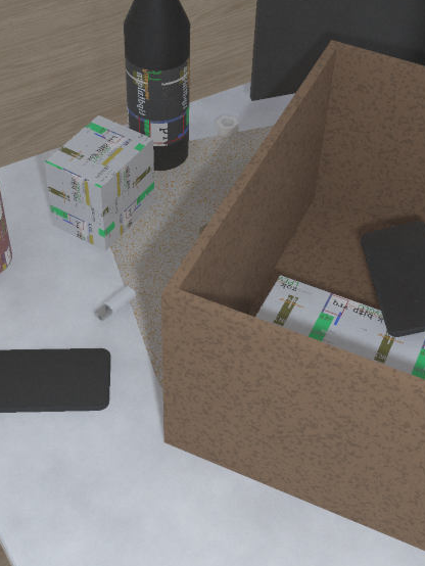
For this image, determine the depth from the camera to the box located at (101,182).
101.2 cm from the camera.
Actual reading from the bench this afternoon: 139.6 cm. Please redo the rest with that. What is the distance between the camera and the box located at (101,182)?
You said it's 139.6 cm.
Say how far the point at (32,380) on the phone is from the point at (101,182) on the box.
I get 31.2 cm.
